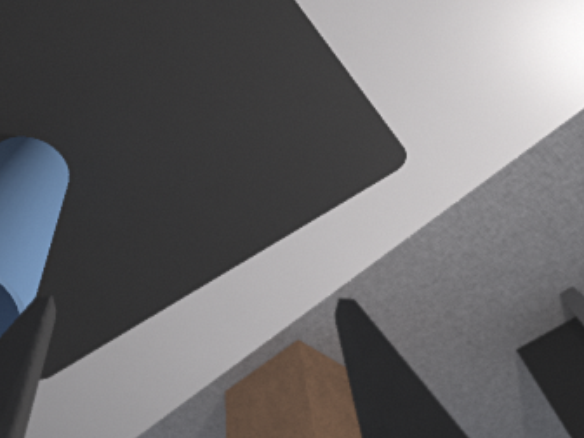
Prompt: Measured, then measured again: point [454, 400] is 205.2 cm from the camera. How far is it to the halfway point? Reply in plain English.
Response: That comes to 102.6 cm.

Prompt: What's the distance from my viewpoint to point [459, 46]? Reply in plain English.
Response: The distance from the camera to point [459, 46] is 25.7 cm.

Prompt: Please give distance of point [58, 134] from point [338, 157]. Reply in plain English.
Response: The direct distance between point [58, 134] and point [338, 157] works out to 16.7 cm.

